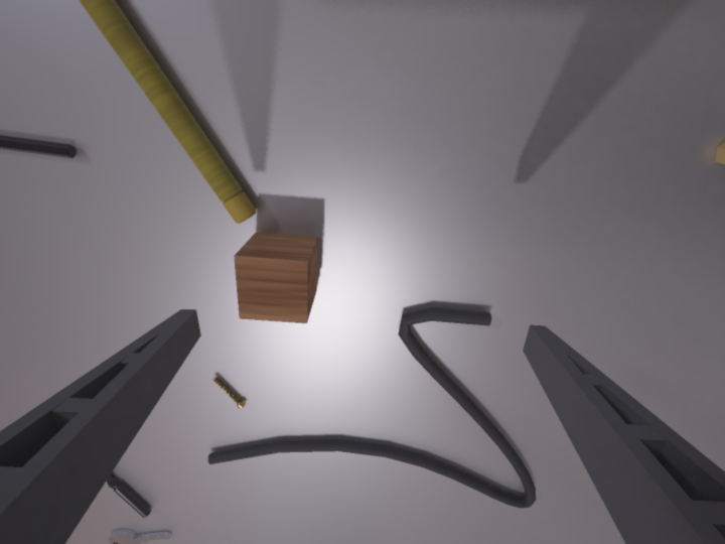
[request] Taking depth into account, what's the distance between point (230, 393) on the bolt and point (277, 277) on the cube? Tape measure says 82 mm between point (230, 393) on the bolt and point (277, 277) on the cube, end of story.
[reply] It's 82 mm.
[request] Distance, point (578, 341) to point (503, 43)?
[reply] 120 mm
